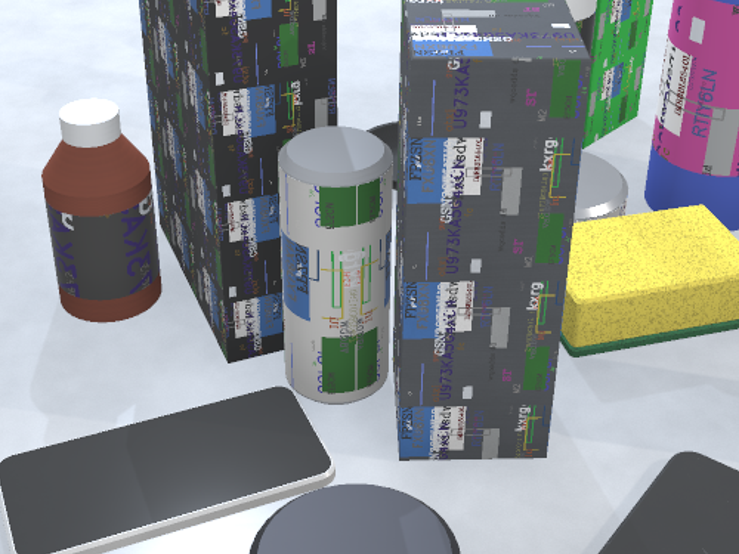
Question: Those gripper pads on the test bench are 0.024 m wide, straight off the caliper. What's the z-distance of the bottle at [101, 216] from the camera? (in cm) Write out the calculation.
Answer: Real size ~ 12.2 cm
Opposite edges: (88, 99), (111, 320)
Apparent size = sqrt((111 - 88)**2 + (320 - 99)**2) = 222 px
Focal length ~ 1210 px
Depth = focal length * real size / apparent size = 1210 * 12.2 / 222 = 66.5 cm
